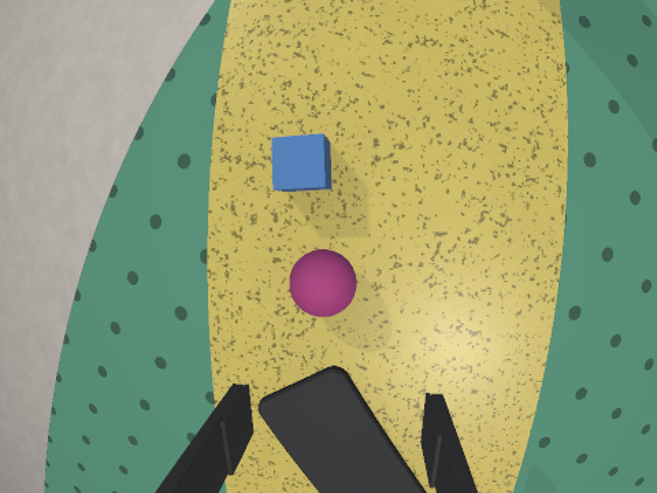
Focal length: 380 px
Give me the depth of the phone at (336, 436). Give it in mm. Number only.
248

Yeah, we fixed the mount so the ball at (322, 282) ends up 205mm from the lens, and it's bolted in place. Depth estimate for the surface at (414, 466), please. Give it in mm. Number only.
251

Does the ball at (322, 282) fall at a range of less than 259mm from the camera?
yep

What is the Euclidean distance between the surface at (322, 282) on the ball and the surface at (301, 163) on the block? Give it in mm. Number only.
66

